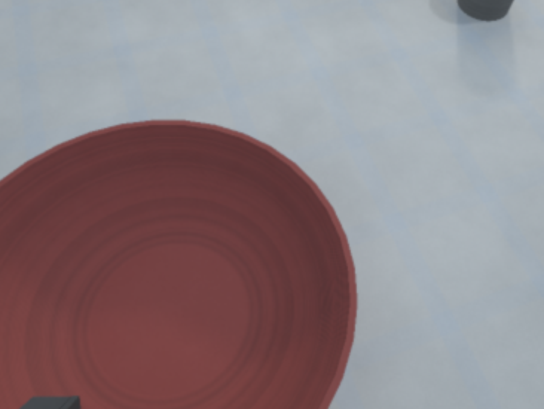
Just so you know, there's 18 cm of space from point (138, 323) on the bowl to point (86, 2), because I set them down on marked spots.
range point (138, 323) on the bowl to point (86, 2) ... 18 cm
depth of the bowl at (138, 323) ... 14.8 cm
